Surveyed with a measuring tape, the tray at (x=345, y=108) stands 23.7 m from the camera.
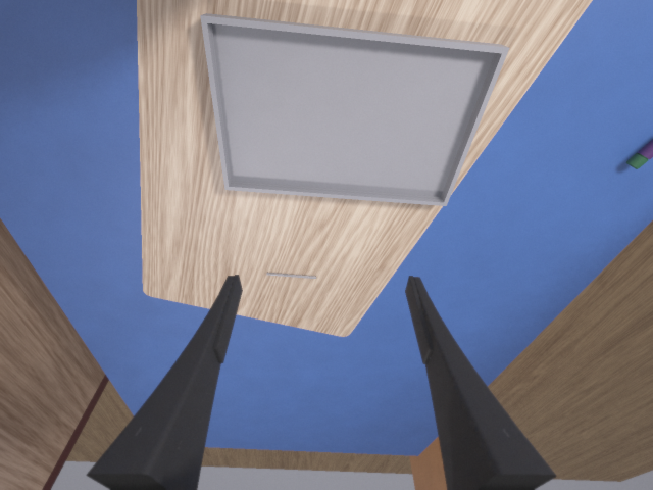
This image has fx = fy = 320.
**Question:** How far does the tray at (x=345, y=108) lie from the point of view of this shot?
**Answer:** That 23.7 m doesn't fit this picture. I'd estimate 23.7 centimeters.

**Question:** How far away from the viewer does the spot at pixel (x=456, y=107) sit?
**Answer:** Approx. 23.6 centimeters.

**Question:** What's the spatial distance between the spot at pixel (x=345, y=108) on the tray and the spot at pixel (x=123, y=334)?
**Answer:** Approx. 42.1 centimeters.

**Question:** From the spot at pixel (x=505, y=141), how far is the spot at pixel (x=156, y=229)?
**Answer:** Approx. 32.8 centimeters.

